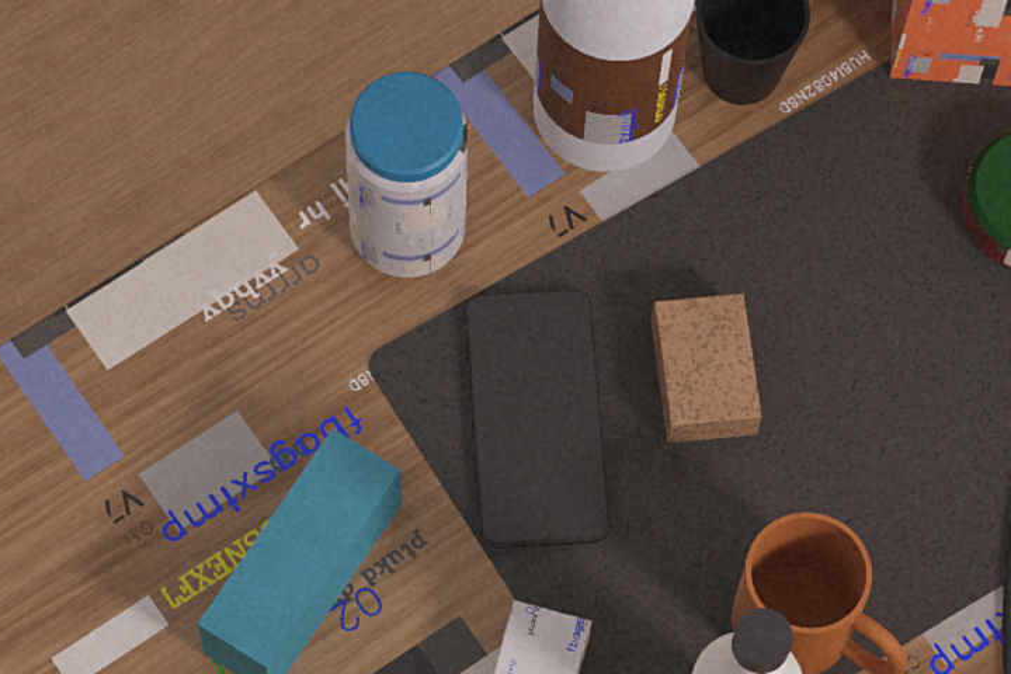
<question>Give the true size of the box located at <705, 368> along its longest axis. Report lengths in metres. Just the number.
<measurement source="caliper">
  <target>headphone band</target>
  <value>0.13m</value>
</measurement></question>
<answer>0.08</answer>
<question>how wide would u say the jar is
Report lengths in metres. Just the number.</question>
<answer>0.07</answer>
